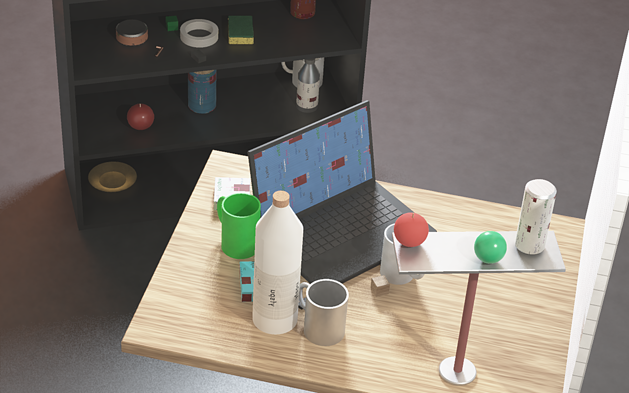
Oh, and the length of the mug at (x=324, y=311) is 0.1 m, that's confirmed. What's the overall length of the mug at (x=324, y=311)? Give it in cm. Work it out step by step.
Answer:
Physical span ≈ 10.0 cm (from the question)
Answer: 10.0 cm
